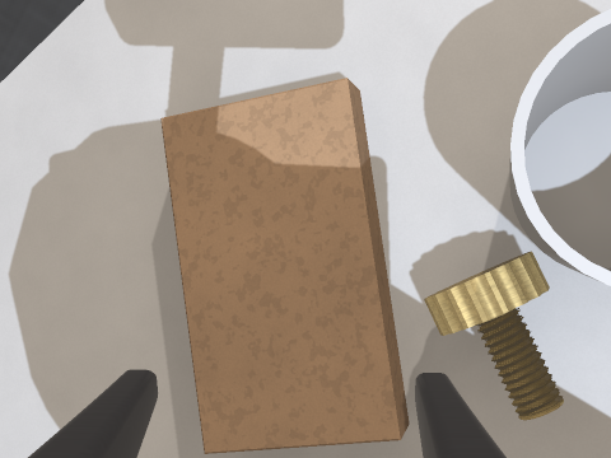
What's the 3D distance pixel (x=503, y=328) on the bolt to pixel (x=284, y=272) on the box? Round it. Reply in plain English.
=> roughly 8 cm
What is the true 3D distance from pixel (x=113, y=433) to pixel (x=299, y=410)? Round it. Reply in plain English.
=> My estimate is 14 cm.
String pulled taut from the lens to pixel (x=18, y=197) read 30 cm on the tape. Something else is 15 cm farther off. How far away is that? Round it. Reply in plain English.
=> It works out to 45 cm.
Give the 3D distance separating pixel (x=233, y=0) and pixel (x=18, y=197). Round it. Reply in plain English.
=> I get 13 cm.
